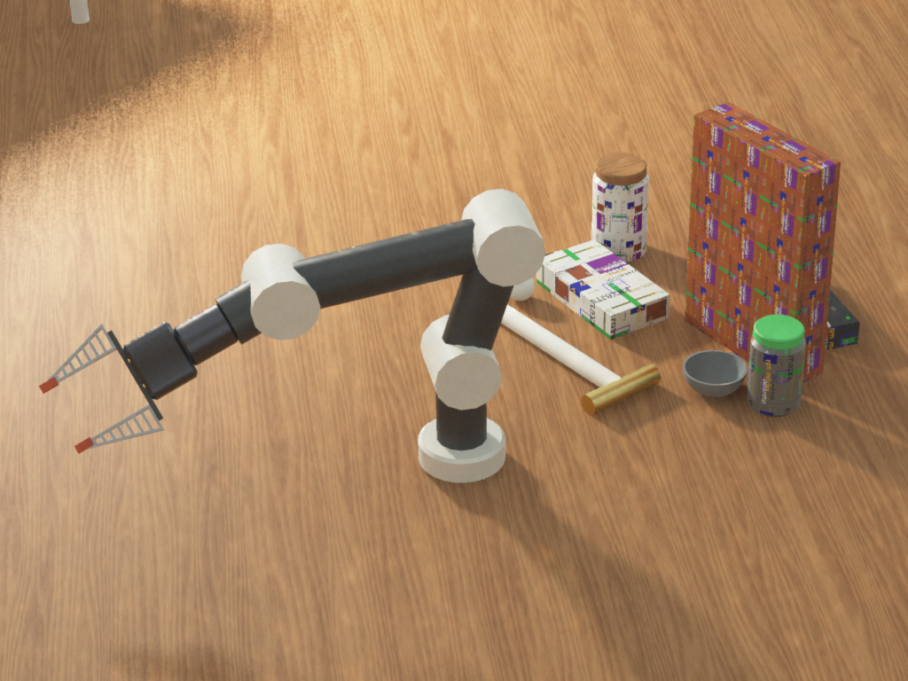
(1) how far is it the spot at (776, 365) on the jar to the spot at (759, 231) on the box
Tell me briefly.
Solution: ~0.17 meters
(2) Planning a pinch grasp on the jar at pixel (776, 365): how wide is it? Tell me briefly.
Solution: I'd estimate 0.07 meters.
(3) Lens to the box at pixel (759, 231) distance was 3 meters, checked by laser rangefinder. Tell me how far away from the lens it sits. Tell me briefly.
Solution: 3 meters from the camera.
